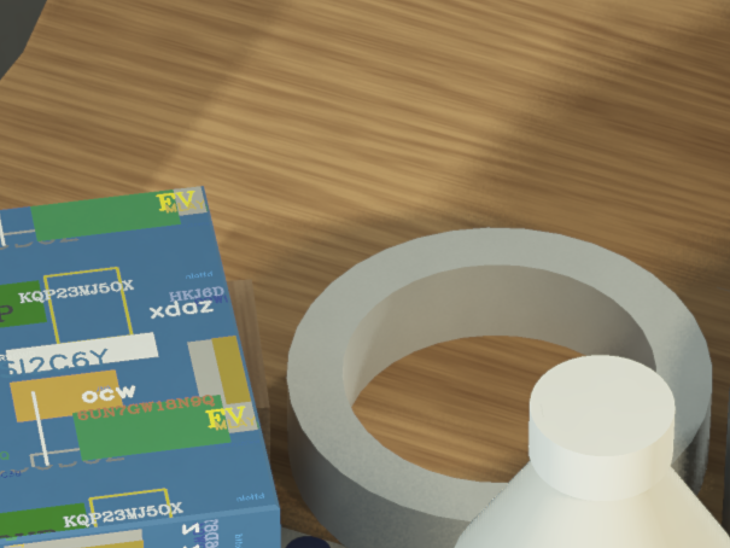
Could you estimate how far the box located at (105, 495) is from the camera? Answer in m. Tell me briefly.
That's 1.27 meters.
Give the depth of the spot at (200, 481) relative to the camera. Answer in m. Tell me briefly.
It's roughly 1.27 meters from the lens.
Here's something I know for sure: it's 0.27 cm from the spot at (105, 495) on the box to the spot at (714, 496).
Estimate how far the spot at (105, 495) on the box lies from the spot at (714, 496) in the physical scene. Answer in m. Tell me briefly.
That 0.27 cm doesn't fit this picture. I'd estimate 0.27 meters.
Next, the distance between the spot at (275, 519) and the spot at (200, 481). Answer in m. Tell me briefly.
Roughly 0.02 meters in a straight line.
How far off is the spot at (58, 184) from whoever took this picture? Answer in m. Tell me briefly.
About 1.59 meters from the camera.
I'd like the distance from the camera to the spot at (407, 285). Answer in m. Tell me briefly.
Around 1.52 meters.
